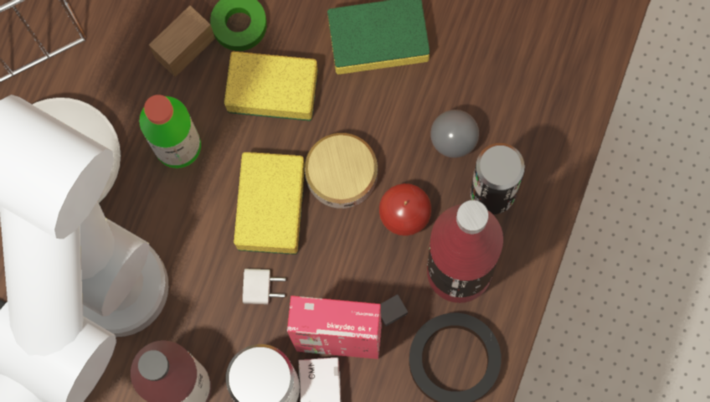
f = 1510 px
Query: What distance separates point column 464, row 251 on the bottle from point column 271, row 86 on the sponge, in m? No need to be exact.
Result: 0.4 meters
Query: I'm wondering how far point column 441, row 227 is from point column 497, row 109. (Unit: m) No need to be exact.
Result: 0.3 meters
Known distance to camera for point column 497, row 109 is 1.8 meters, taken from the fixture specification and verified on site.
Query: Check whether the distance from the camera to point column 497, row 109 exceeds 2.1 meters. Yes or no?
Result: no
